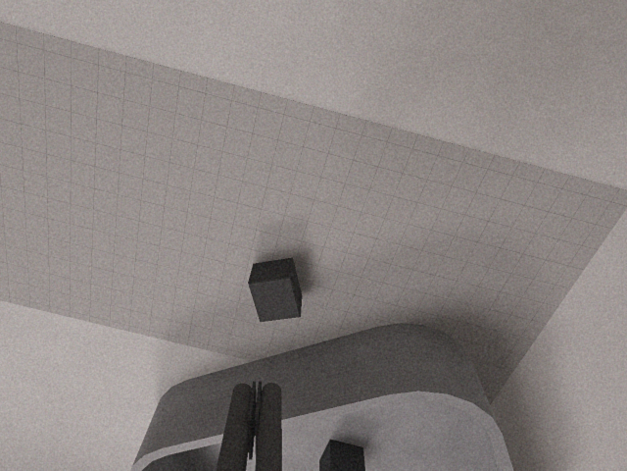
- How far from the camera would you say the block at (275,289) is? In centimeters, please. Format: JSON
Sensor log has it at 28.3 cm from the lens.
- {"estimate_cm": 28.3}
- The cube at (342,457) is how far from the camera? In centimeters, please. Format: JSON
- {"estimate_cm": 37.2}
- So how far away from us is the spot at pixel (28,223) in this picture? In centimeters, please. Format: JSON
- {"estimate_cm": 29.2}
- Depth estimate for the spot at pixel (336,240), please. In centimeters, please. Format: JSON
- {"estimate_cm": 29.4}
